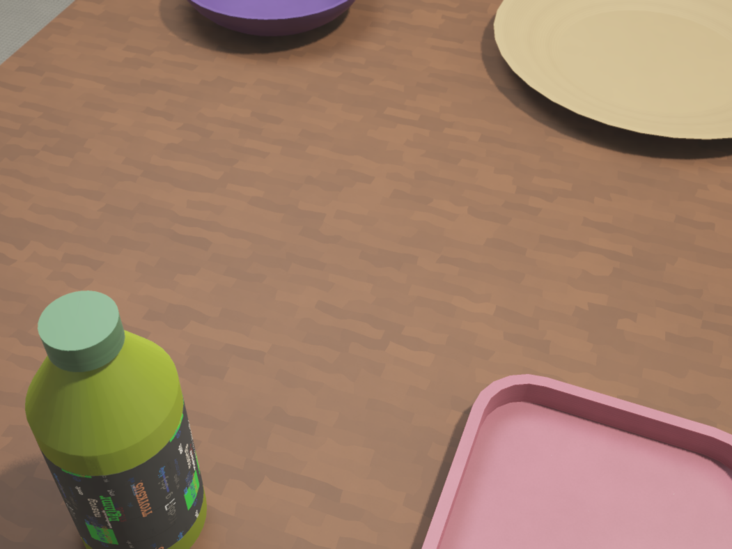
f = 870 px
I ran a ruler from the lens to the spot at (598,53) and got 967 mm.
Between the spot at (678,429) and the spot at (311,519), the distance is 259 mm.
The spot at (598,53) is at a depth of 967 mm.
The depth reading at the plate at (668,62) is 957 mm.
